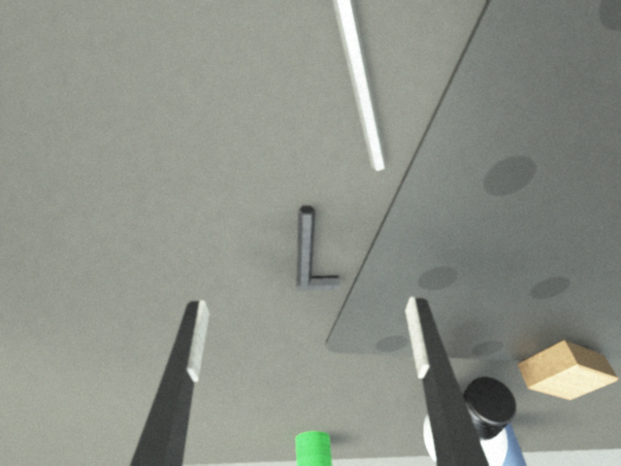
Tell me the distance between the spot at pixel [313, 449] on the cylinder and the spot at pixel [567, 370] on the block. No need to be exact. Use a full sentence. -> Measured point to point, the spot at pixel [313, 449] on the cylinder and the spot at pixel [567, 370] on the block are 18 cm apart.
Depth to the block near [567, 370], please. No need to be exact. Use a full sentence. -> The camera sees the block near [567, 370] at a depth of 22 cm.
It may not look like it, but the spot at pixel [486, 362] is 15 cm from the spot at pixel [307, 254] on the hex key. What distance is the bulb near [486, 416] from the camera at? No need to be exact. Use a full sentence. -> The z-distance from the camera to the bulb near [486, 416] is 20 cm.
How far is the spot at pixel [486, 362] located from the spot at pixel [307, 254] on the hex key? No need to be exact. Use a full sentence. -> The spot at pixel [307, 254] on the hex key and the spot at pixel [486, 362] are 15 cm apart.
